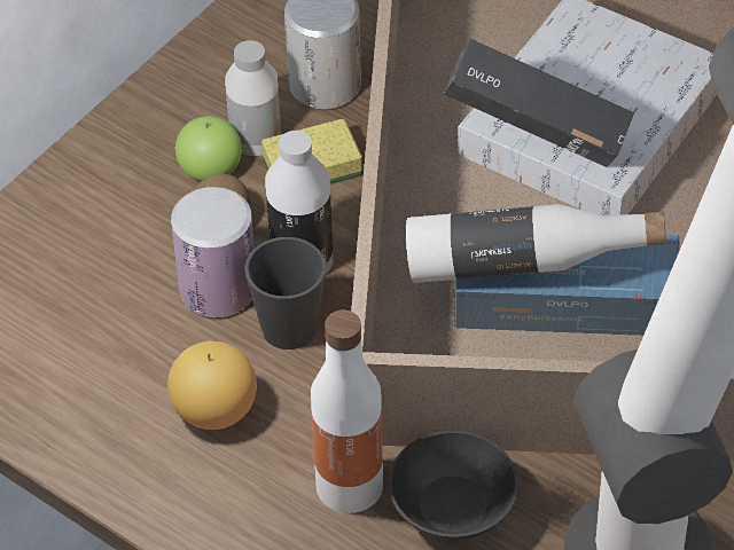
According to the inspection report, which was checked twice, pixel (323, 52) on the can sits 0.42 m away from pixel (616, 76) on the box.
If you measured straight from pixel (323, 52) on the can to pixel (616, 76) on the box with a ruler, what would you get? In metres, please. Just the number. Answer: 0.42
